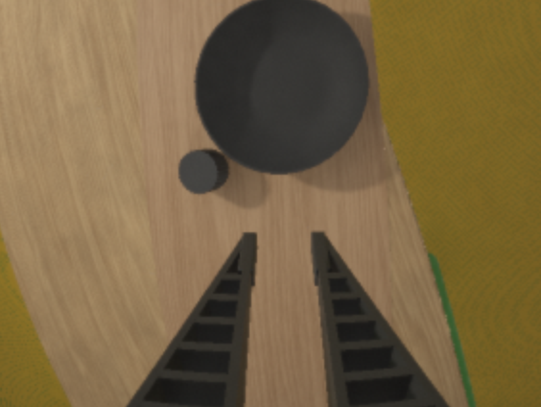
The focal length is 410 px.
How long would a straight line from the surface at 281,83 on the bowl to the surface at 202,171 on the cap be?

12.3 centimetres

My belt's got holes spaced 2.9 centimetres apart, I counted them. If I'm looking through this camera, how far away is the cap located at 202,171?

42.7 centimetres

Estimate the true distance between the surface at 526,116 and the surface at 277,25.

110.3 centimetres

